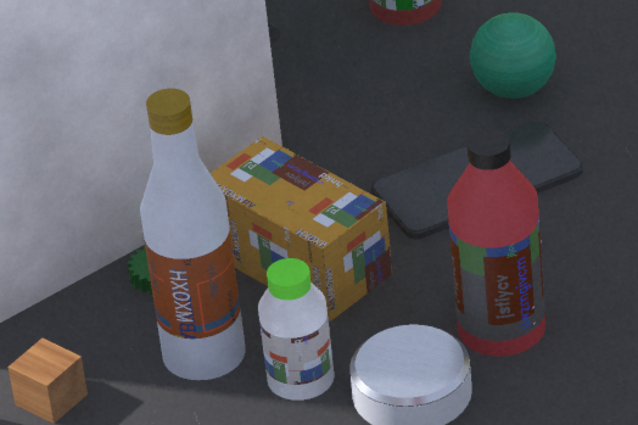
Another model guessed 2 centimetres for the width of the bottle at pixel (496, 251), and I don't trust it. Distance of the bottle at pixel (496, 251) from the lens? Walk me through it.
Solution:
Actual size ≈ 6.3 cm
Edges: (451, 245), (540, 239)
Size in pixels = √((540 − 451)² + (245 − 239)²) = 89 px
Focal length ≈ 3760 px
Distance from the camera = focal length × actual size ÷ size in pixels = 3760 × 6.3 ÷ 89 = 266.2 cm
